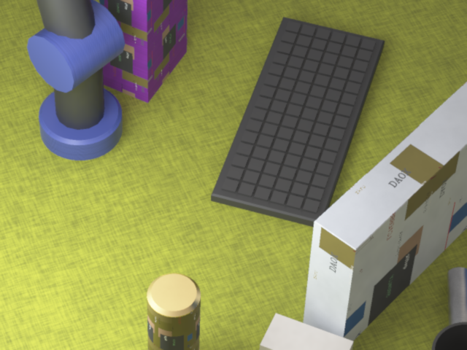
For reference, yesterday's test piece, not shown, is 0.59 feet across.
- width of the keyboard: 0.4 feet.
